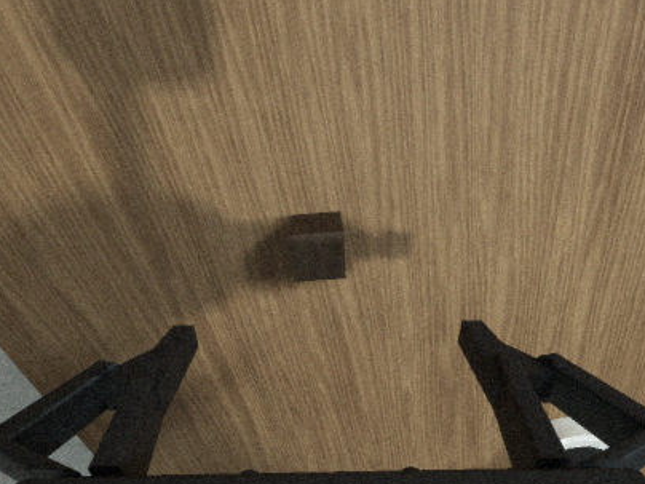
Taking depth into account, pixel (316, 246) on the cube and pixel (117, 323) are 0.17 m apart.
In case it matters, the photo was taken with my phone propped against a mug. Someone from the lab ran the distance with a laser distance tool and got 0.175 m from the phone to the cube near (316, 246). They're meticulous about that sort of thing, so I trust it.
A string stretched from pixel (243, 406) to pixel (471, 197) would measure 0.251 m.
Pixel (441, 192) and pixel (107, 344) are 0.267 m apart.
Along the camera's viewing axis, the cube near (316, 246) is 0.175 m out.
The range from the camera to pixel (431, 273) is 0.219 m.
